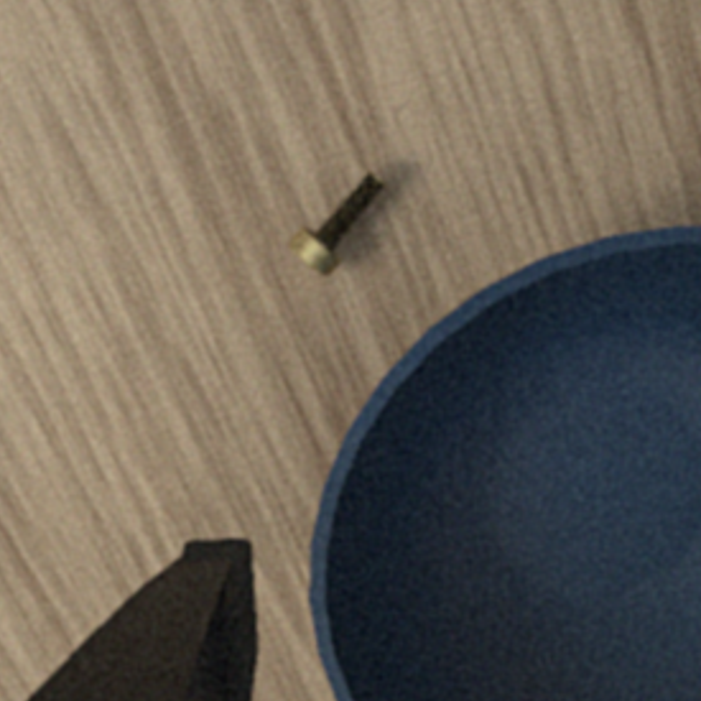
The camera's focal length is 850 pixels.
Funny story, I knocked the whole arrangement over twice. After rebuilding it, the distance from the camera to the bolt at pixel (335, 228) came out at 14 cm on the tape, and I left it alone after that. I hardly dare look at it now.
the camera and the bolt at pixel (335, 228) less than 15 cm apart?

Yes.

